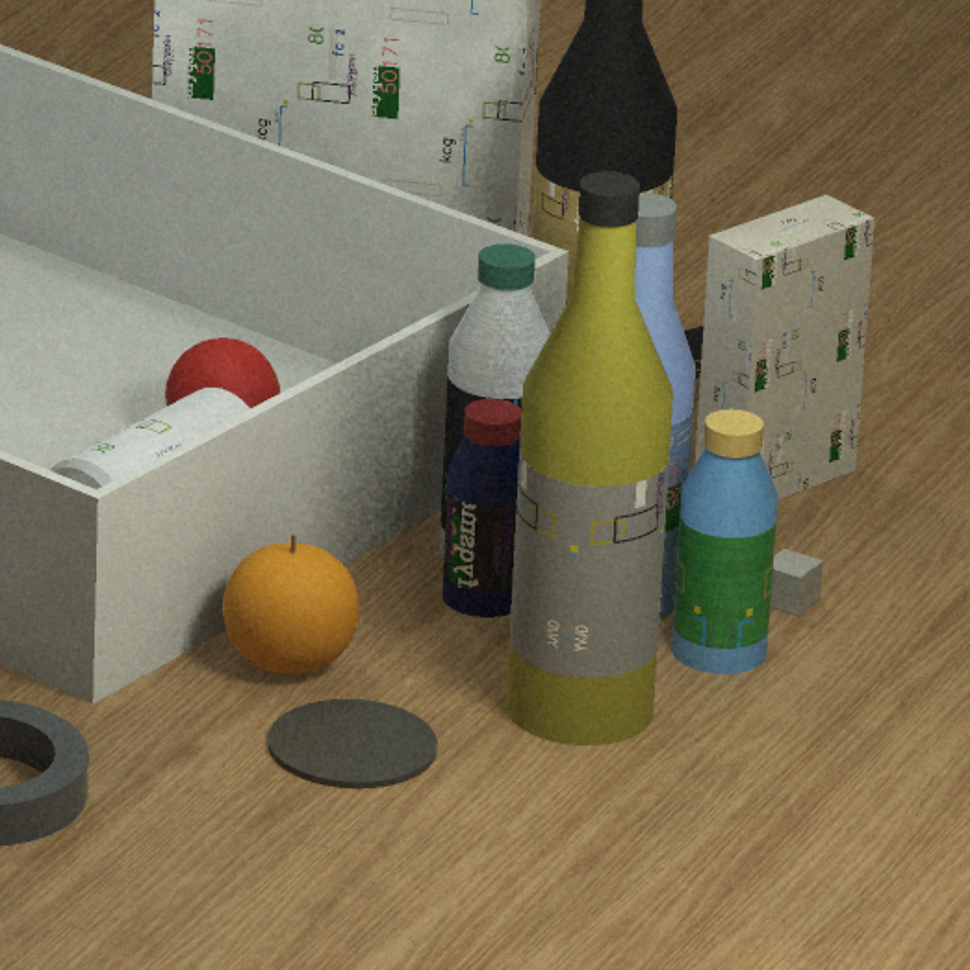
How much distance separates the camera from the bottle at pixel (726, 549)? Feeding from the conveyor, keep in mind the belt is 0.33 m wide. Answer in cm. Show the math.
Actual size ≈ 14.3 cm
Edges: (718, 672), (734, 410)
Apparent size = √((734 - 718)² + (672 - 410)²) = 262 px
Focal length ≈ 7250 px
Distance = focal length · actual size / apparent size = 7250 · 14.3 / 262 = 395.7 cm
